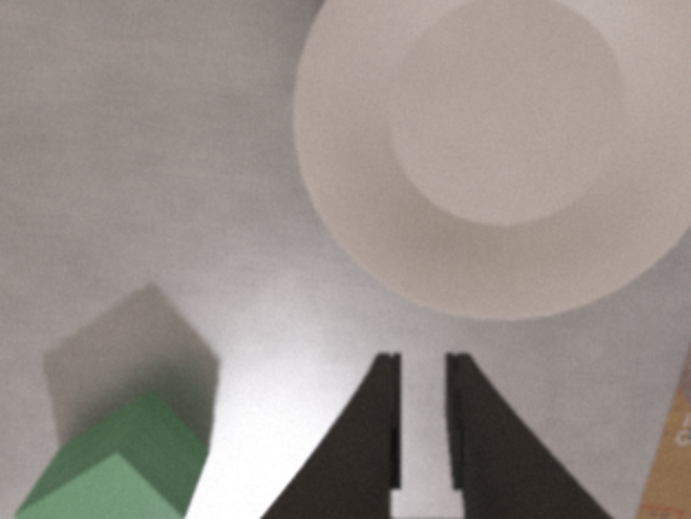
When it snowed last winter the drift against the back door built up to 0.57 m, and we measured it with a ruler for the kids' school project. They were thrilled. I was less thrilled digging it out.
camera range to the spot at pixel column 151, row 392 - 0.34 m
